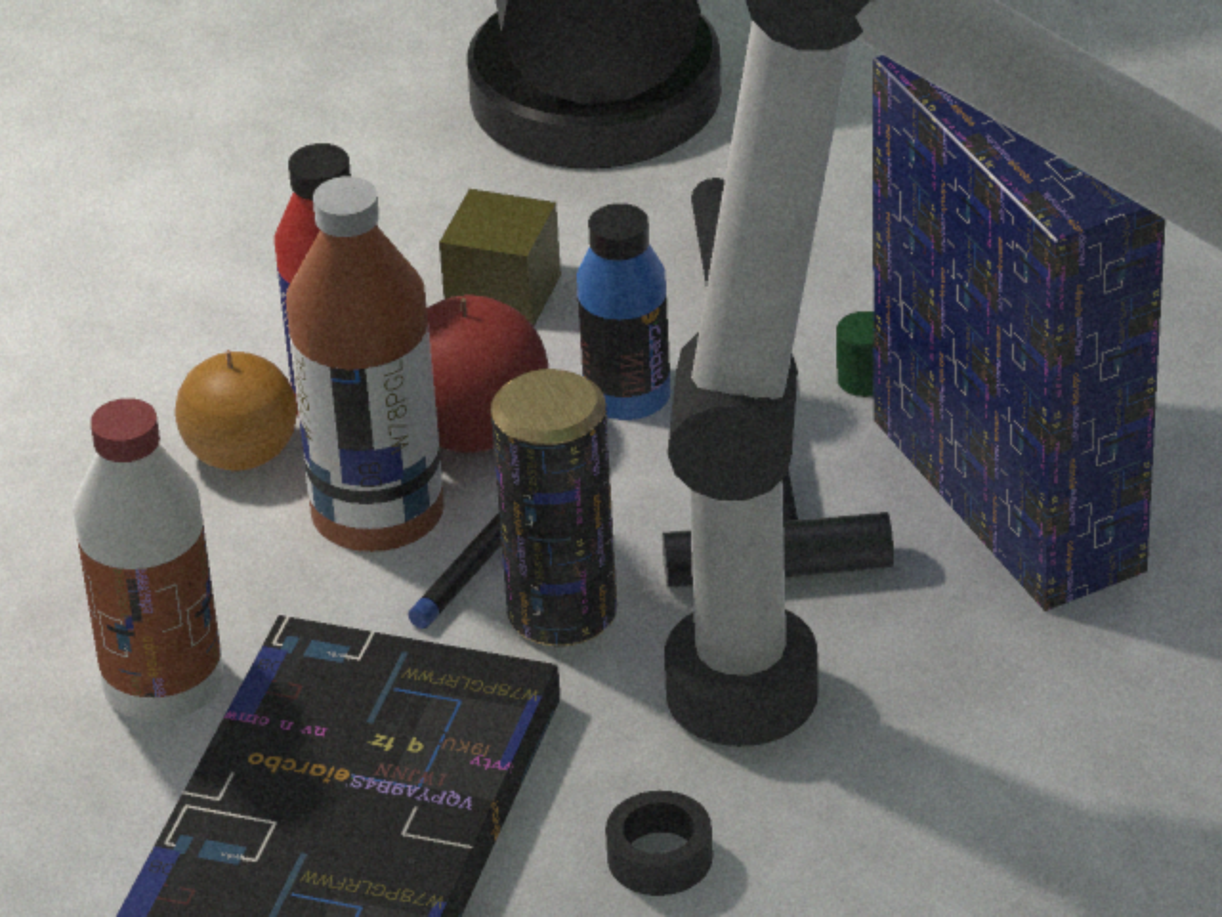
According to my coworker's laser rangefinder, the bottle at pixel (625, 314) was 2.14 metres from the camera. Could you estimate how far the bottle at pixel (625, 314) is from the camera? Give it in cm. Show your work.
Distance ≈ 214.0 cm (as stated)
No estimate is needed, so the answer is 214.0 cm.
